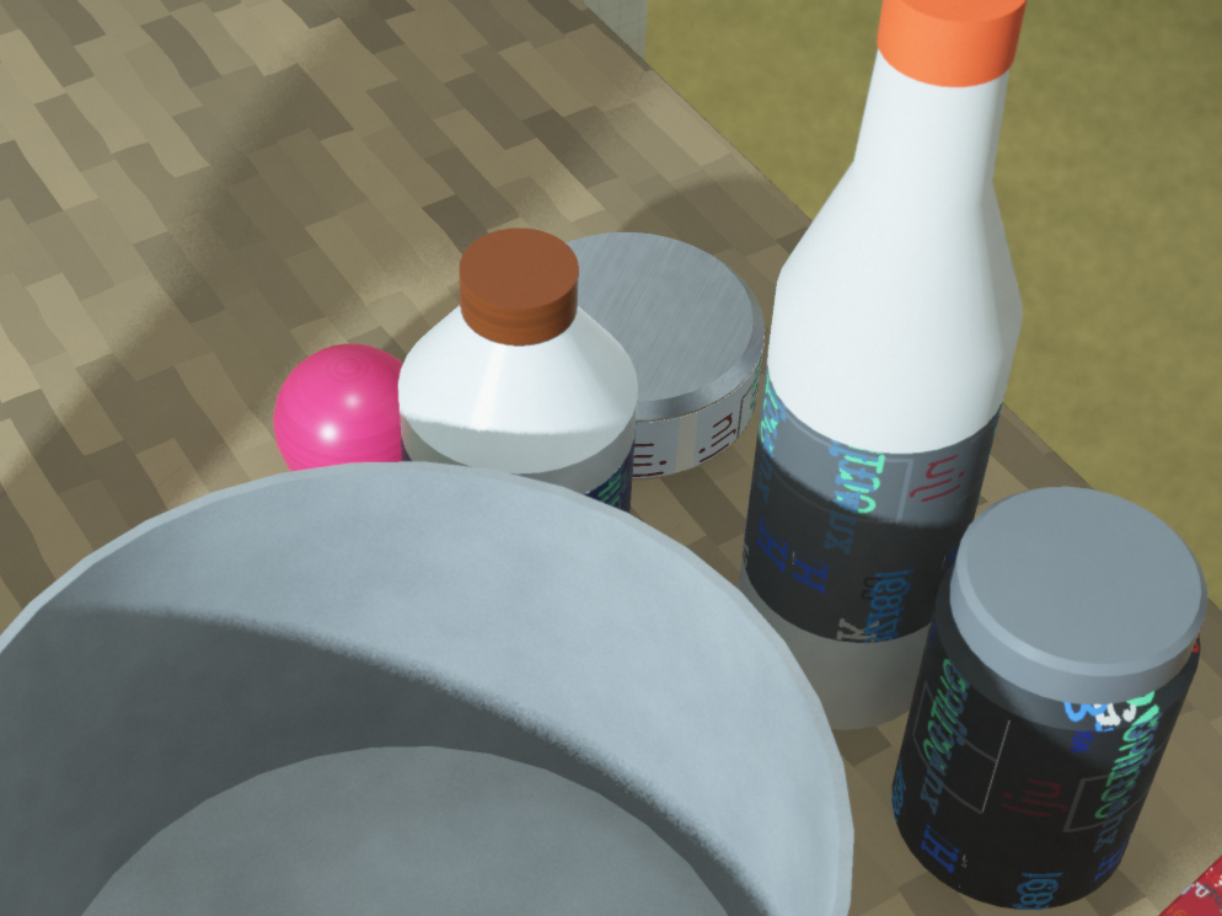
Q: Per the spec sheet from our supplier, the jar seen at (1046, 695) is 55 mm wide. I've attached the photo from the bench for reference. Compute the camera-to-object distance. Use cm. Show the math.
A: True size = 5.5 cm (as stated)
Edges: (924, 650), (1166, 744)
Apparent size = sqrt((1166 - 924)**2 + (744 - 650)**2) = 260 px
Focal length ~ 2170 px
Distance from the camera = focal length * true size / apparent size = 2170 * 5.5 / 260 = 45.9 cm
